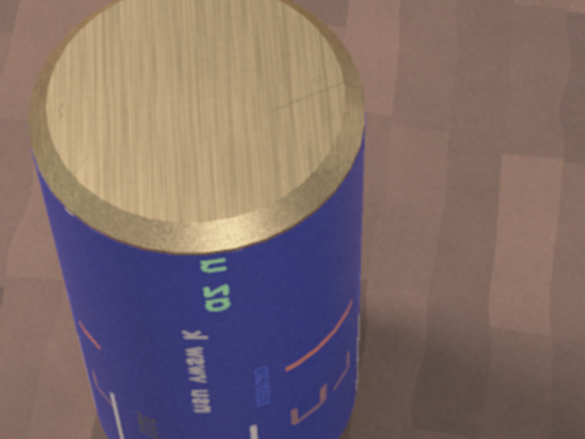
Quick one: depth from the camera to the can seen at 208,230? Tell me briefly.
The can seen at 208,230 sits about 12.7 inches away.

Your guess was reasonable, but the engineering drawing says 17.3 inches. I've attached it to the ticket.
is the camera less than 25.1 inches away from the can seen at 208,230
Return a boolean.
True

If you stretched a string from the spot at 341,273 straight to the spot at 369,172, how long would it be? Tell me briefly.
6.3 inches

